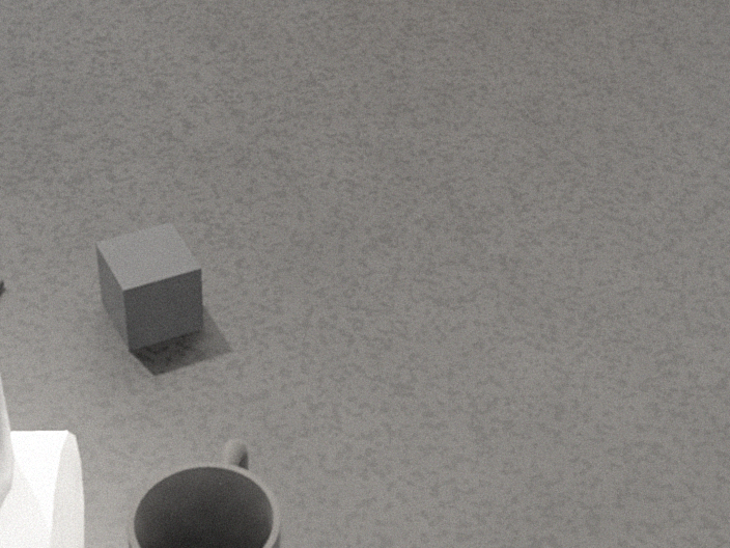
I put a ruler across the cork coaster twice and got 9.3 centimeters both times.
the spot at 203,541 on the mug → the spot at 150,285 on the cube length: 16.9 centimeters
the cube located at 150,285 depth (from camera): 72.6 centimeters
